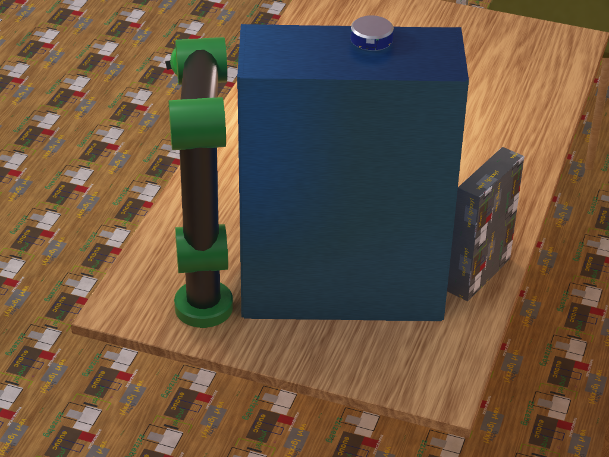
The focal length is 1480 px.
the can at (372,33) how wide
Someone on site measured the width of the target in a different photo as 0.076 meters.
0.08 meters
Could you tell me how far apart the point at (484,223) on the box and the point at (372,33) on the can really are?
0.54 meters
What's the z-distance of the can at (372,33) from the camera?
2.92 meters
